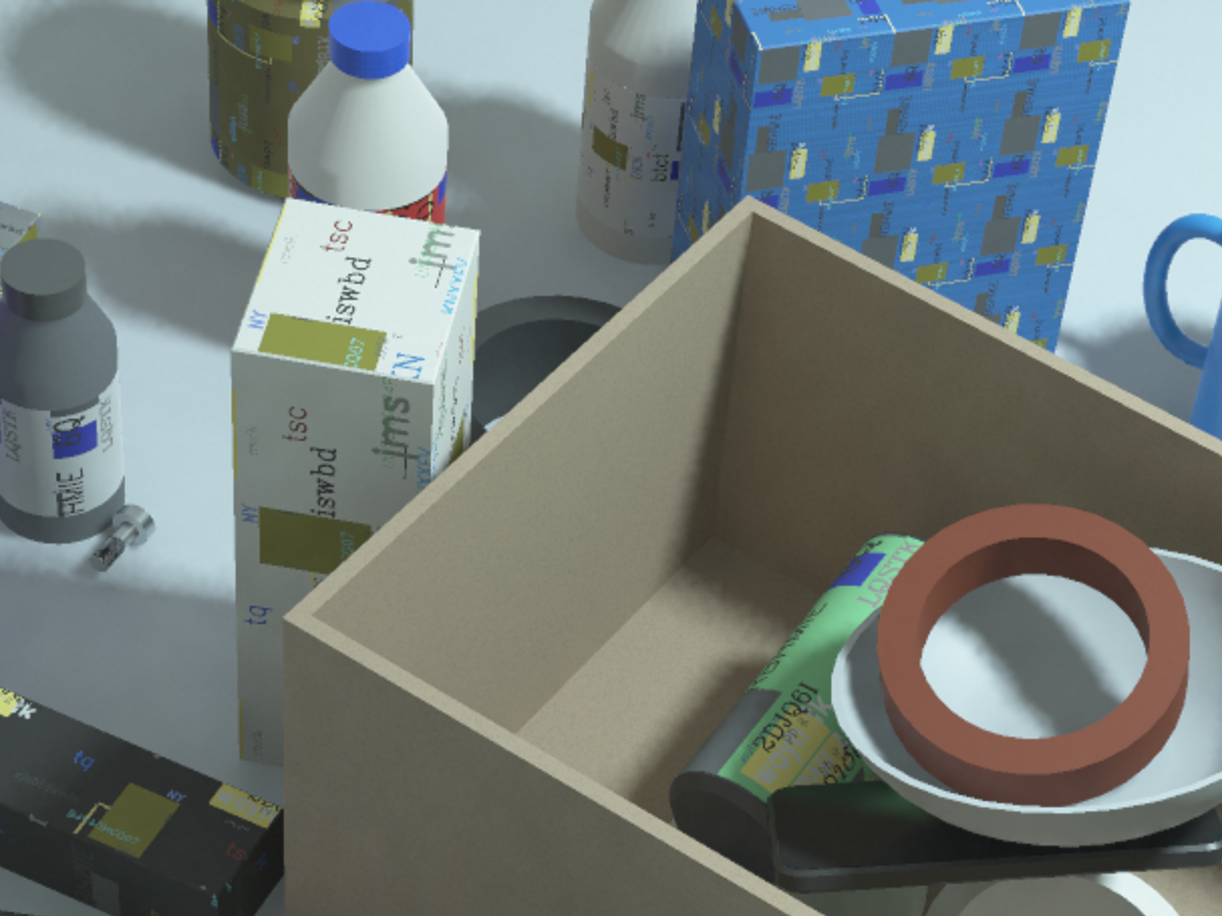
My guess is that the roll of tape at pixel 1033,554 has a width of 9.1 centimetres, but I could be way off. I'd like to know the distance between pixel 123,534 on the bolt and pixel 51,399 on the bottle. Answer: The vector from pixel 123,534 on the bolt to pixel 51,399 on the bottle has a length of 6.9 centimetres.
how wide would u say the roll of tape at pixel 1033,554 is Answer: The true width of the roll of tape at pixel 1033,554 is 10.1 centimetres.
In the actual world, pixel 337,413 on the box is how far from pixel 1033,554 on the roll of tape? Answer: A straight line from pixel 337,413 on the box to pixel 1033,554 on the roll of tape would be 23.4 centimetres long.
